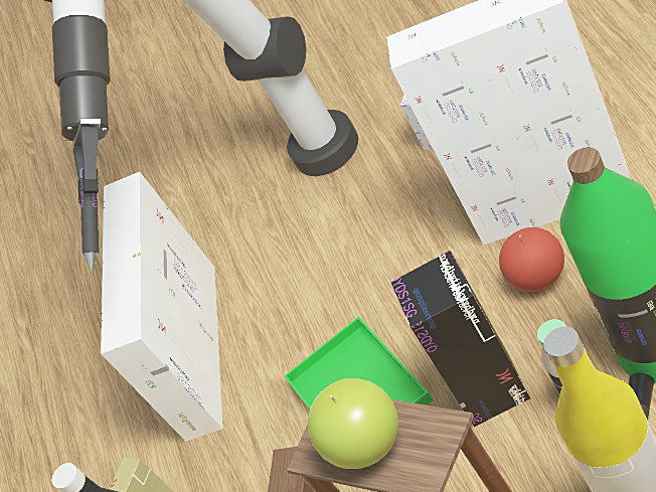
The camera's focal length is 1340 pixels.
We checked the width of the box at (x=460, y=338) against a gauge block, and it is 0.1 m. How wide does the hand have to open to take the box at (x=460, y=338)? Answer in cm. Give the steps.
Actual size = 10.0 cm (from the question)
There's nothing to calculate: the width is 10.0 cm.
